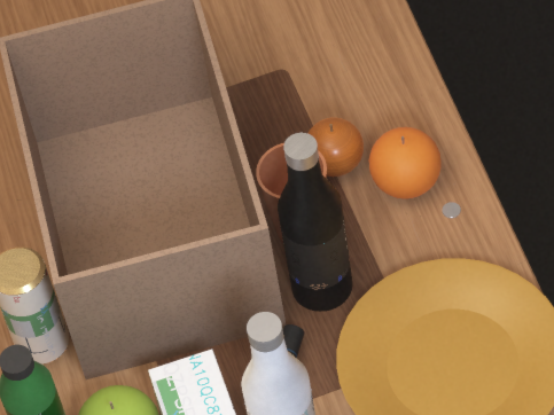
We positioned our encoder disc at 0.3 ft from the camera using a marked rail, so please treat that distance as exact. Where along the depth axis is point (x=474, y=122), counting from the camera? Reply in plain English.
The camera is separated from point (x=474, y=122) by 10.8 ft.
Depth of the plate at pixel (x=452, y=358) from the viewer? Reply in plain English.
Along the camera's viewing axis, the plate at pixel (x=452, y=358) is 7 ft out.
